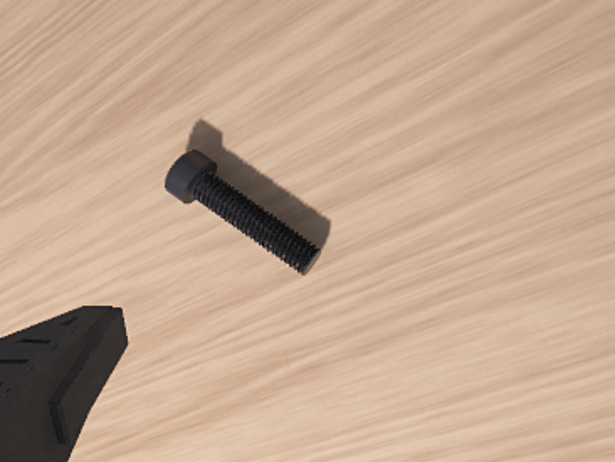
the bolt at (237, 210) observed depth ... 19.1 centimeters
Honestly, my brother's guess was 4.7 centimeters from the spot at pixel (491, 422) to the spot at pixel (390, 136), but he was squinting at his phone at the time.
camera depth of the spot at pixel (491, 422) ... 19.2 centimeters
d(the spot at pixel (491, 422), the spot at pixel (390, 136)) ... 9 centimeters
